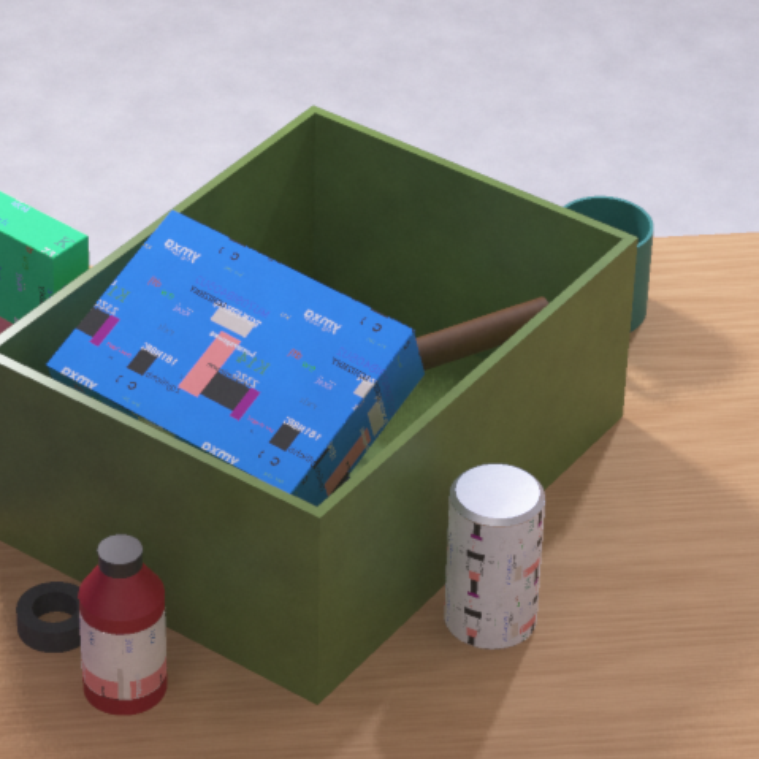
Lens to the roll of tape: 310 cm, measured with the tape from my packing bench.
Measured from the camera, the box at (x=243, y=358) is 305 cm away.
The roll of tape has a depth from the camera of 310 cm.
